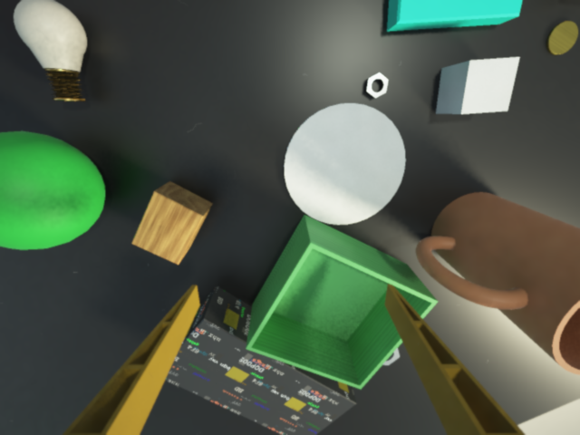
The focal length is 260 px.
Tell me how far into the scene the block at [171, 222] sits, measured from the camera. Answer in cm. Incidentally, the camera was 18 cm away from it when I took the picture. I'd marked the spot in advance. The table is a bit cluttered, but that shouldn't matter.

18

